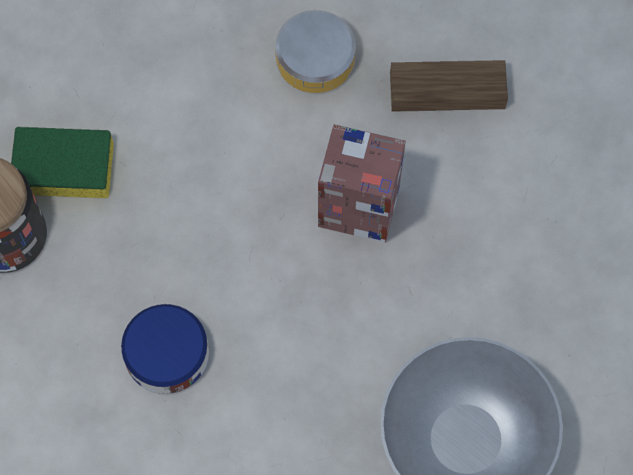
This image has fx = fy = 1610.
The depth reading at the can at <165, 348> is 1.58 m.
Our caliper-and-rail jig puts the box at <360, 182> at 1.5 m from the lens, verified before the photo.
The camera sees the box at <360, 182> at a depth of 1.5 m.
